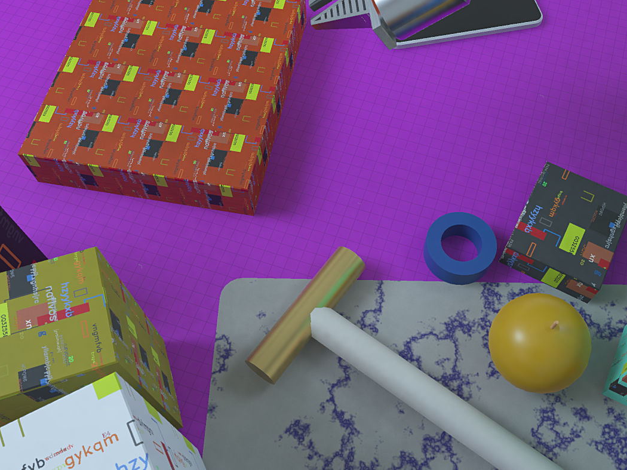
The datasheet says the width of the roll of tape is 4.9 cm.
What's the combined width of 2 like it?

9.8 cm

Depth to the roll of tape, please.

48.1 cm

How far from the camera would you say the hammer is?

42.1 cm

